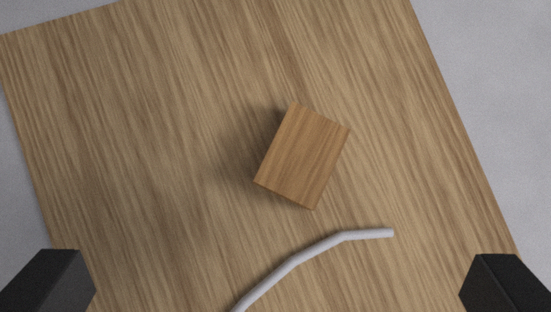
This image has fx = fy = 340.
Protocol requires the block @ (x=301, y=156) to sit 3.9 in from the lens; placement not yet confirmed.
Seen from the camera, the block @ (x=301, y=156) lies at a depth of 6 in.
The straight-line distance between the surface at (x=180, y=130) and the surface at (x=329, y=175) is 3 in.
